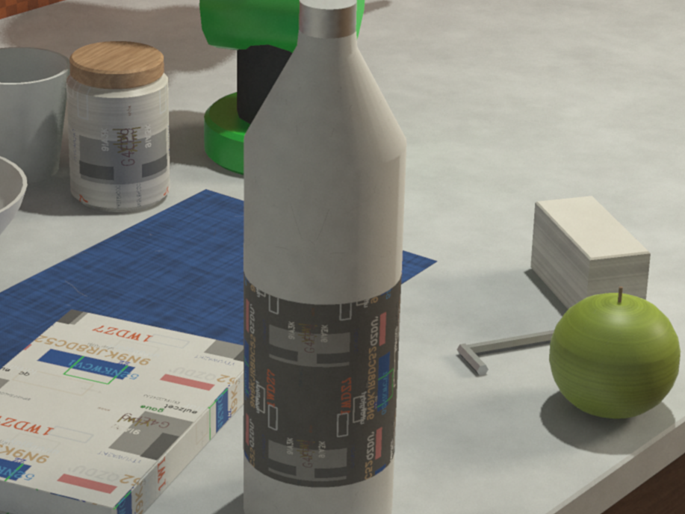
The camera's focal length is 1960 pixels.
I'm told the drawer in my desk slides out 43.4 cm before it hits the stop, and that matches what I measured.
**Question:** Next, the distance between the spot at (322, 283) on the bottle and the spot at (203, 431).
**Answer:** Around 20.2 cm

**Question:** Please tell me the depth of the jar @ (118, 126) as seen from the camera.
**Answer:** Around 149.8 cm

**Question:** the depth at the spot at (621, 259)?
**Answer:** Around 135.6 cm

